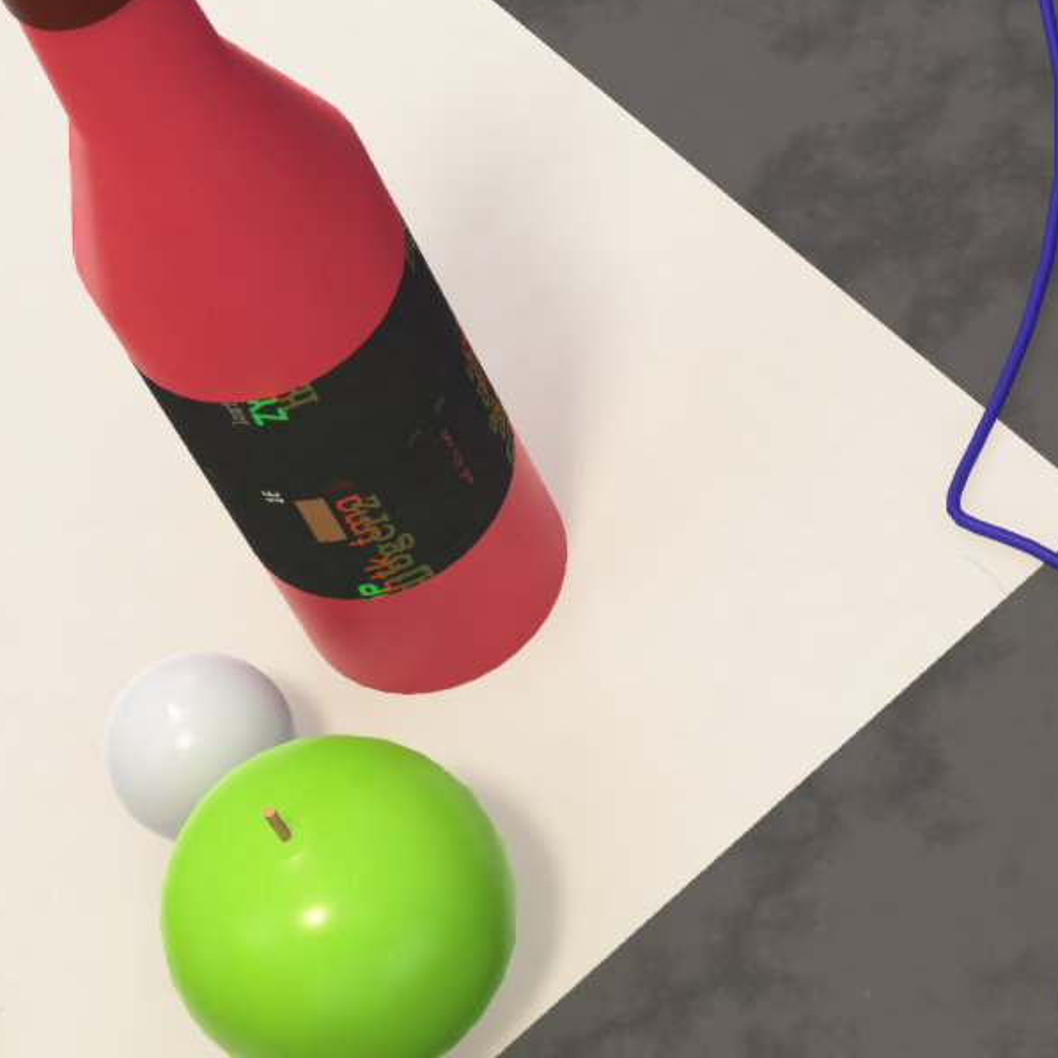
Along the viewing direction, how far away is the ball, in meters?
Somewhere near 0.963 m.
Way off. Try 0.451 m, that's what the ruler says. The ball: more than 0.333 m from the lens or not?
Yes.
